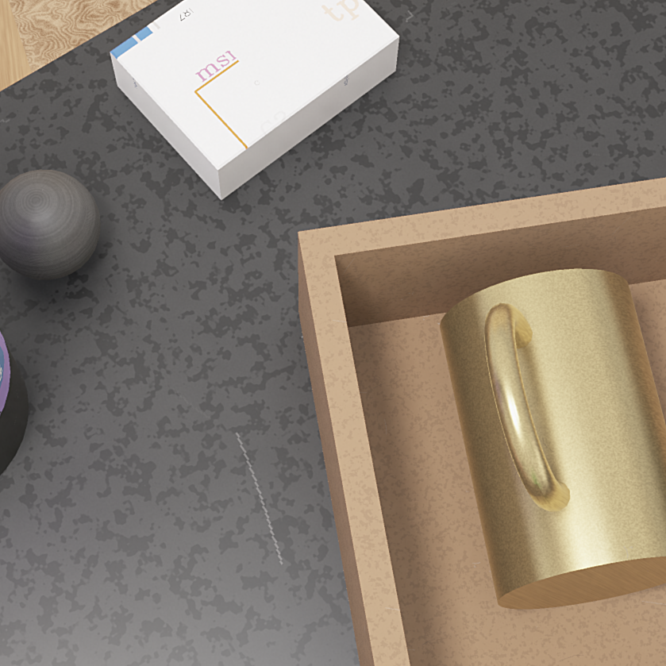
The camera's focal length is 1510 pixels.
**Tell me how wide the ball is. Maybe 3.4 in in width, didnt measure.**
1.6 in

